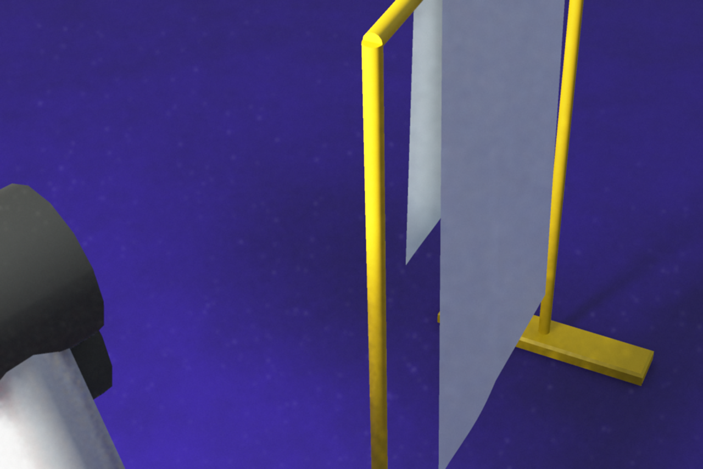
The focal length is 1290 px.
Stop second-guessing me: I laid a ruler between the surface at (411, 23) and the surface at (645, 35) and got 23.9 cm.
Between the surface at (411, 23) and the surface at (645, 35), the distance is 23.9 cm.
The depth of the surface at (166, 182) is 114.7 cm.
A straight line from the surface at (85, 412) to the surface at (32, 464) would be 2.7 cm long.
